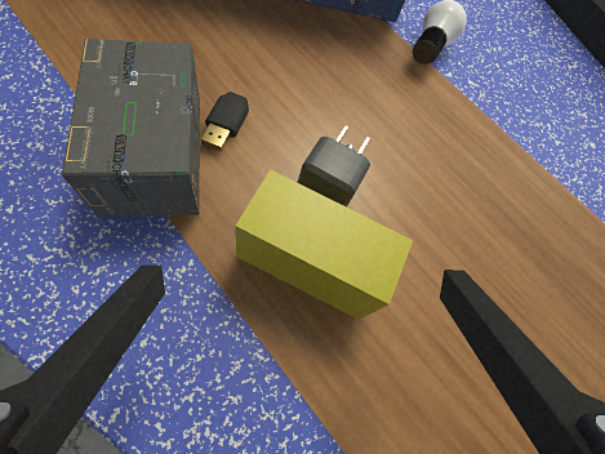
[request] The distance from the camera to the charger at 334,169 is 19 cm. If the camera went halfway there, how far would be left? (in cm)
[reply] 9.5 centimeters
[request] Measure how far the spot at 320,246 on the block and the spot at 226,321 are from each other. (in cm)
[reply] 6.8 centimeters
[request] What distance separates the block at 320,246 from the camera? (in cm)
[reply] 16.4 centimeters
